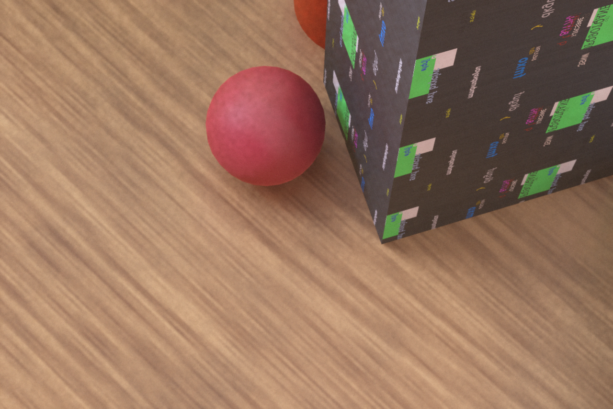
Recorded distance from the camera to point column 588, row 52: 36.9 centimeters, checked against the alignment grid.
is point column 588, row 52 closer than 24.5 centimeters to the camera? nope
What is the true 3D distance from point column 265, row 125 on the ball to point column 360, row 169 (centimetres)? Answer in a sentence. In the real scene, point column 265, row 125 on the ball and point column 360, row 169 are separated by 4.1 centimeters, point to point.
